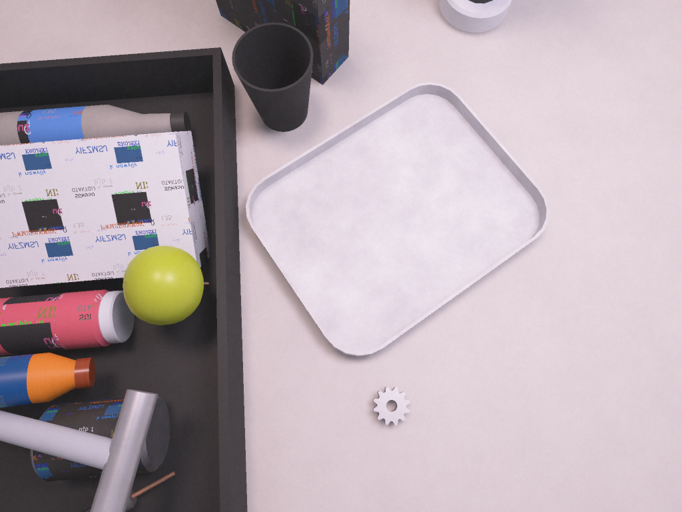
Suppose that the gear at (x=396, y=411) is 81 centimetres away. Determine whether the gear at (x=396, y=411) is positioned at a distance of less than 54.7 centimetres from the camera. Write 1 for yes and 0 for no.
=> 0
